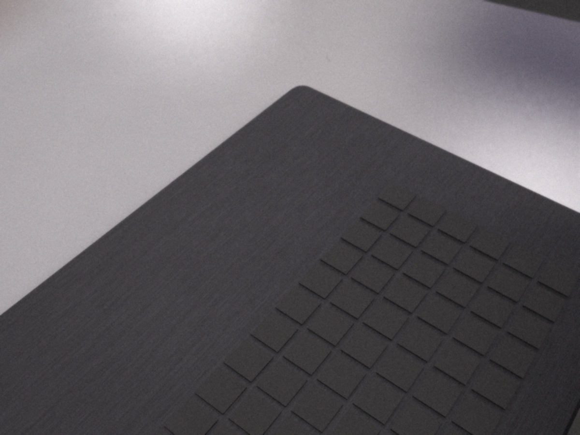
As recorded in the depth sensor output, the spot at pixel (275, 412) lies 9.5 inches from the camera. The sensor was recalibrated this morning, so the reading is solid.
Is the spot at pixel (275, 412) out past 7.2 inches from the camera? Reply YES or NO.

YES

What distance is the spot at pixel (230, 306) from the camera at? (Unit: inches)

The camera is separated from the spot at pixel (230, 306) by 10.8 inches.

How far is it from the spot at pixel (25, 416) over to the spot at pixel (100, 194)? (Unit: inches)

The Euclidean distance from the spot at pixel (25, 416) to the spot at pixel (100, 194) measures 4.9 inches.

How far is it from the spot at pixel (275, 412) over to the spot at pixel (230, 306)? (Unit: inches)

The spot at pixel (275, 412) and the spot at pixel (230, 306) are 2 inches apart.

